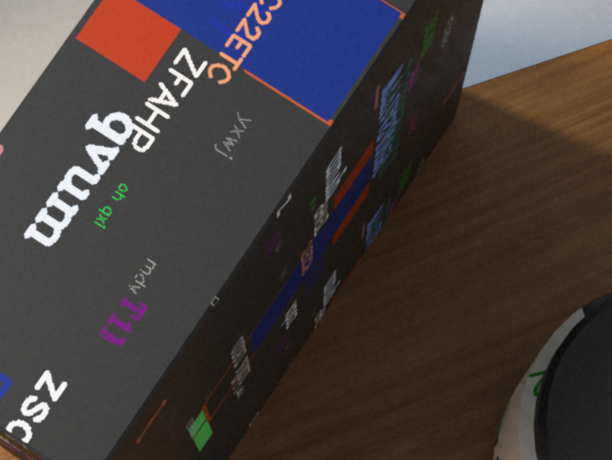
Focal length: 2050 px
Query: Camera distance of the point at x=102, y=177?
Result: Roughly 42.8 cm.
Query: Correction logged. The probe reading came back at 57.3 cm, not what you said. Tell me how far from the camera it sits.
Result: 57.3 cm.
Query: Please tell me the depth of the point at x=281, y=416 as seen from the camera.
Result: Roughly 83.9 cm.
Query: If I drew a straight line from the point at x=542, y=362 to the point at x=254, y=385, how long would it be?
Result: Roughly 11.1 cm.
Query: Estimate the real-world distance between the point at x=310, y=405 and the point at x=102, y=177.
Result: Roughly 28.7 cm.
